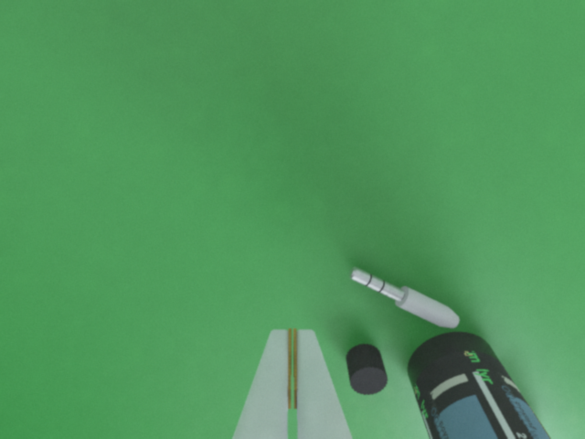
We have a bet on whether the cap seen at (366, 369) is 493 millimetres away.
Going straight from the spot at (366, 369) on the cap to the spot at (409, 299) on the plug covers 44 millimetres.
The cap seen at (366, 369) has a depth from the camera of 208 millimetres.
